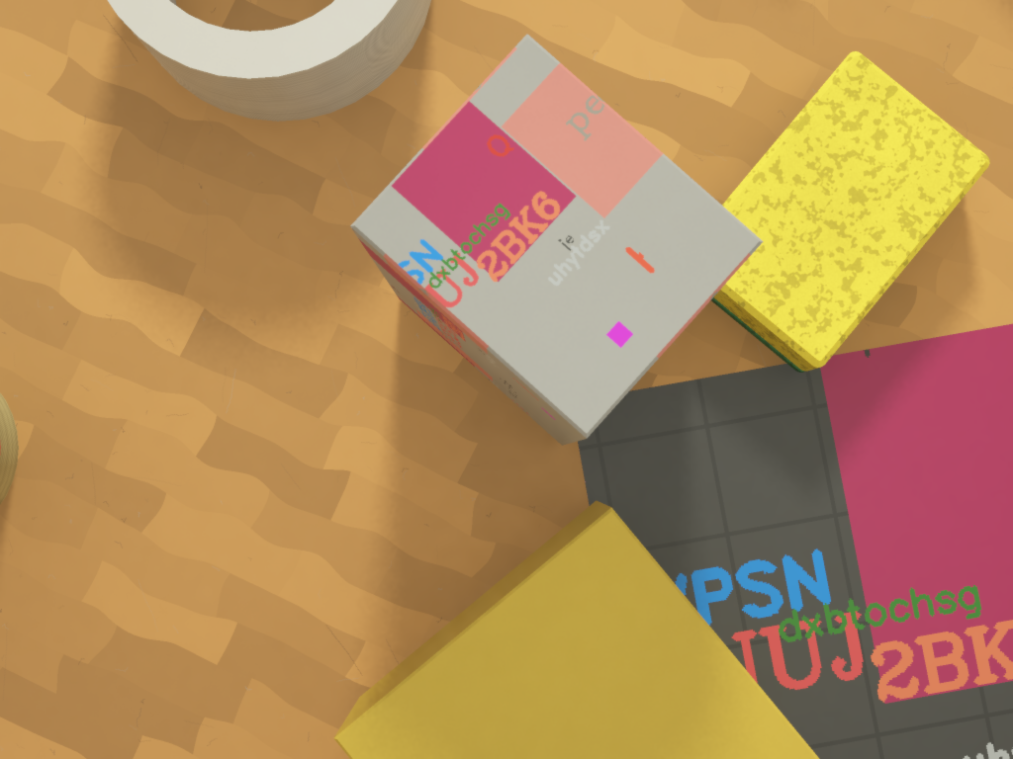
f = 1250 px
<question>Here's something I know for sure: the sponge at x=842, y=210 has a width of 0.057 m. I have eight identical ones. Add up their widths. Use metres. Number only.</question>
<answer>0.456</answer>
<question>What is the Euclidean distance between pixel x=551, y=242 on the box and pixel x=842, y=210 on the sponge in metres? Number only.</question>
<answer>0.147</answer>
